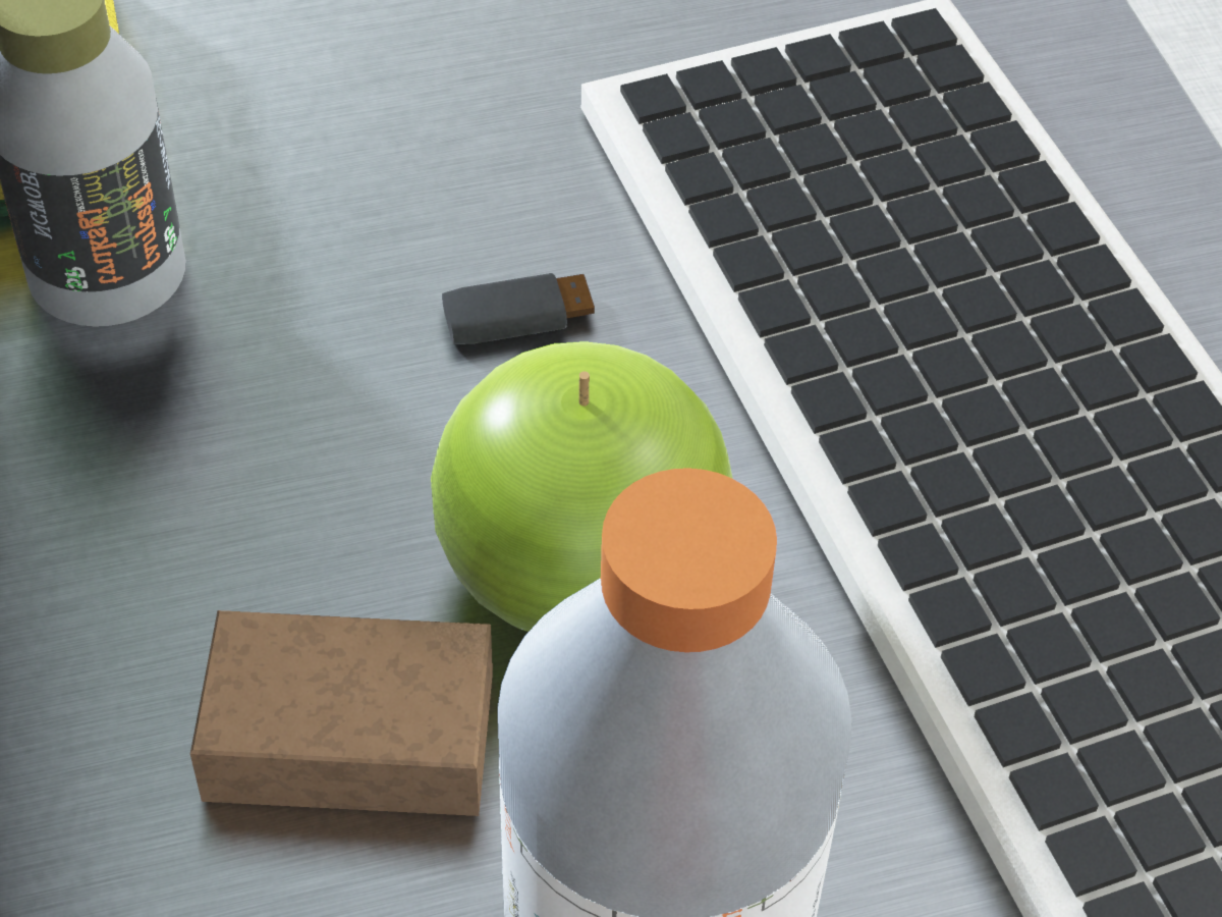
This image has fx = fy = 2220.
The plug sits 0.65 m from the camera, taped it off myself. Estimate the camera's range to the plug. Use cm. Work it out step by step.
Depth ≈ 65.0 cm (as stated)
There's nothing to calculate: the depth is 65.0 cm.
